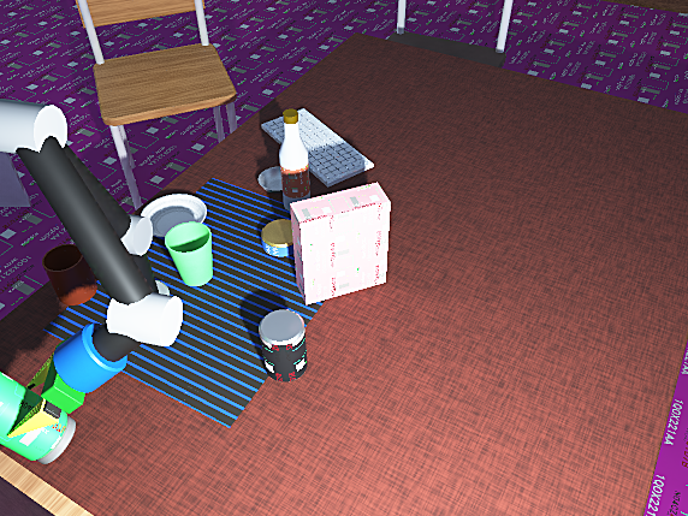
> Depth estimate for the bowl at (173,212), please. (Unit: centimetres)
137.6 cm
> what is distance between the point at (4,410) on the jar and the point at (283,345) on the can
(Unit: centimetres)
39.5 cm
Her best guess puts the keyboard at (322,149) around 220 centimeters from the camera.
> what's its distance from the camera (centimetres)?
152 cm
